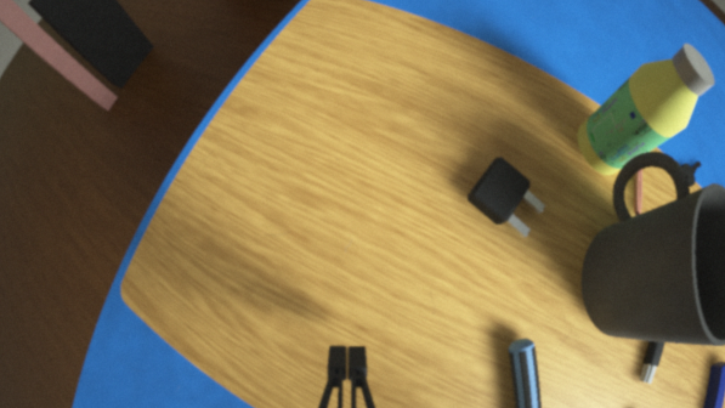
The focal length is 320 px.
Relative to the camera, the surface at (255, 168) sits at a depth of 22.3 cm.
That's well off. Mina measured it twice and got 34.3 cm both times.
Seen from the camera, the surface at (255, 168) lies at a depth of 34.3 cm.
